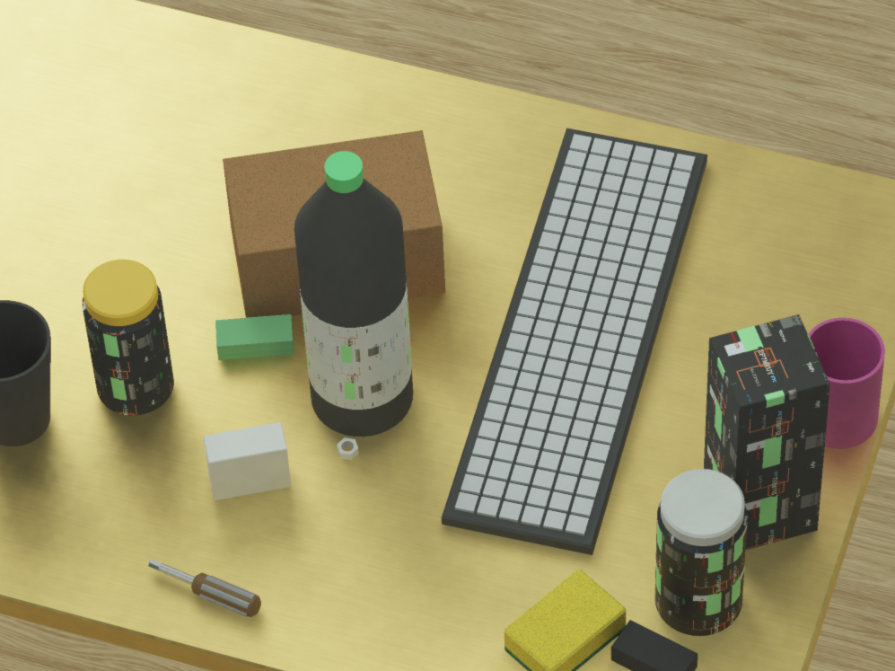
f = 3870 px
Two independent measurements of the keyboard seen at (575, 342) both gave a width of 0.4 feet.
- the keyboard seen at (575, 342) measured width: 0.4 feet
